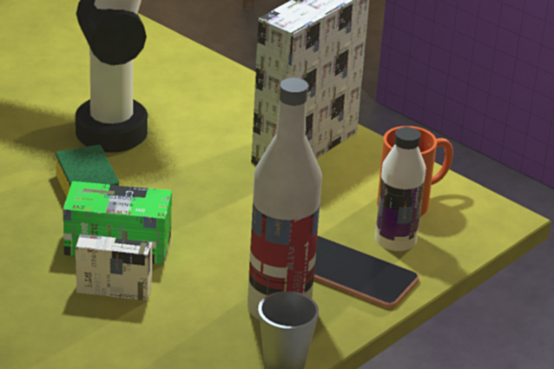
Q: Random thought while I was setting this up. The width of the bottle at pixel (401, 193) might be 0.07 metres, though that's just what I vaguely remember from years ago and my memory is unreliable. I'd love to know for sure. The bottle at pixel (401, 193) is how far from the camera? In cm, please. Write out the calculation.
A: True span ≈ 5.0 cm
Endpoints: (381, 186), (422, 191)
Apparent span = sqrt((422 - 381)^2 + (191 - 186)^2) = 41 px
Focal length ≈ 1770 px
Distance = focal length * true span / apparent span = 1770 * 5.0 / 41 = 215.9 cm
